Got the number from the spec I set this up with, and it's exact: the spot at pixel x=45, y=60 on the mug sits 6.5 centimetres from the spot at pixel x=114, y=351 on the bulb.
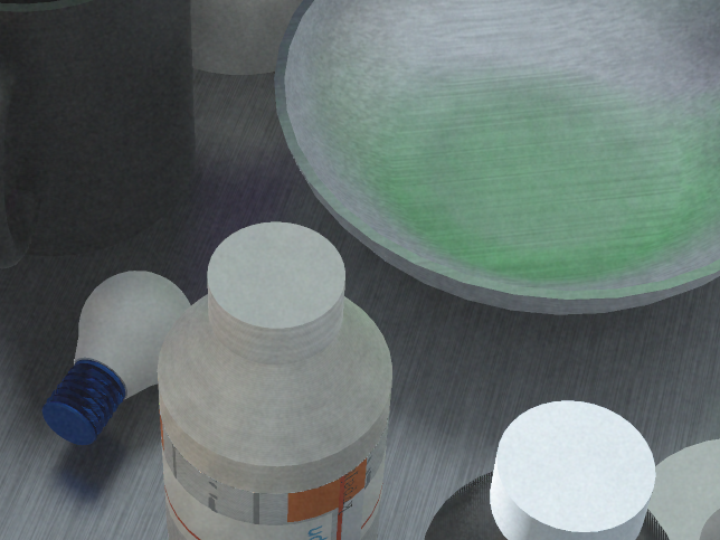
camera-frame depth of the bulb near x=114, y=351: 41.6 centimetres.
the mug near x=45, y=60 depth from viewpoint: 41 centimetres.
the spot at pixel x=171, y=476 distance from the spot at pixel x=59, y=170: 9.7 centimetres.
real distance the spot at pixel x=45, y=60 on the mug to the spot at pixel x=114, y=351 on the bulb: 6.5 centimetres.
